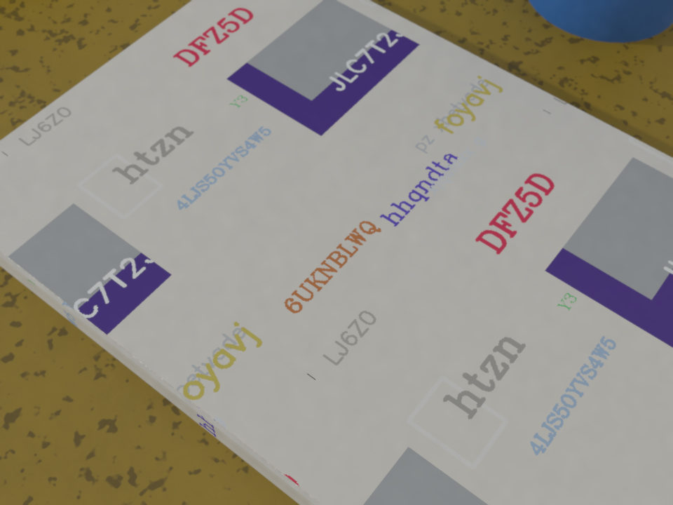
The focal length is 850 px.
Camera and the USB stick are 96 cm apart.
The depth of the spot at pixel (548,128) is 27.5 cm.
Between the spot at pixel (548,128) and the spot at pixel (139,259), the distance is 13.5 cm.
